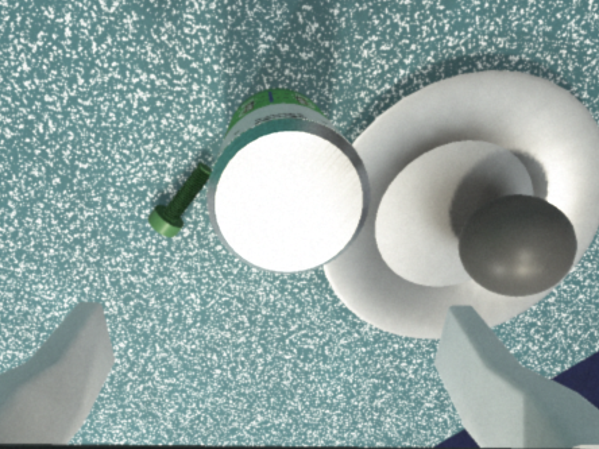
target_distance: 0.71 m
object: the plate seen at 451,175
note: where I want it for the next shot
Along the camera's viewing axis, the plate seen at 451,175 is 0.29 m out.
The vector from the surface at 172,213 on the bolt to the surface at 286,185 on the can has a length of 0.14 m.
